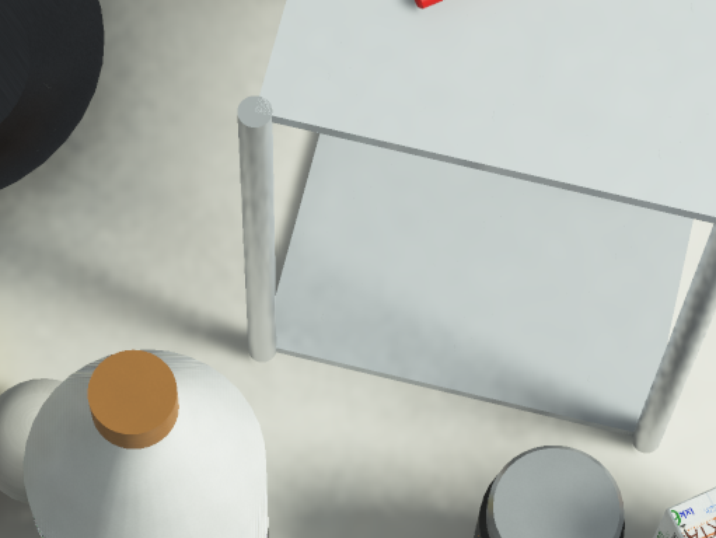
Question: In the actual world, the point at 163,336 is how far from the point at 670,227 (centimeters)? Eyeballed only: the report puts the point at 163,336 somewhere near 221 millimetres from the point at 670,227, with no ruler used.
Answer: 24.4 centimeters.

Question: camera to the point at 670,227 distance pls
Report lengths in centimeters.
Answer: 122.9 centimeters.

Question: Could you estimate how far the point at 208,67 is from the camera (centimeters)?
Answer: 126.1 centimeters.

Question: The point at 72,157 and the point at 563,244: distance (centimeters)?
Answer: 23.7 centimeters.

